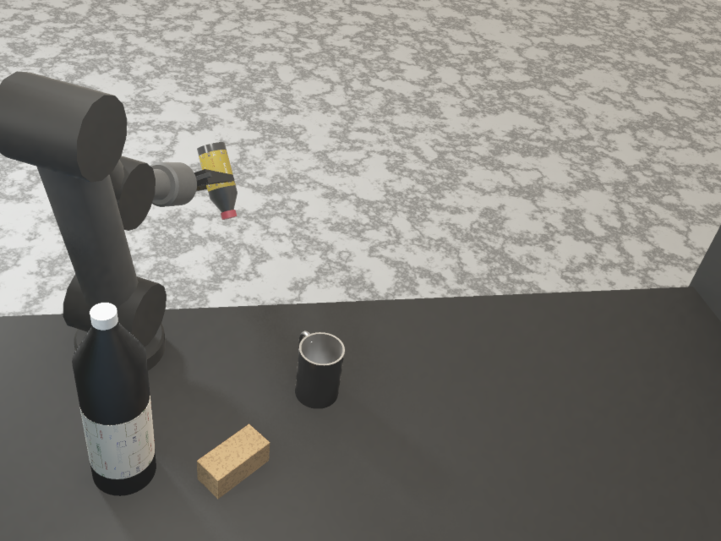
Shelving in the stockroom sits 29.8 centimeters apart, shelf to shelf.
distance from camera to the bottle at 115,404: 92.8 centimeters
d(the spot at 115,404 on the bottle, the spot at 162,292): 30.8 centimeters
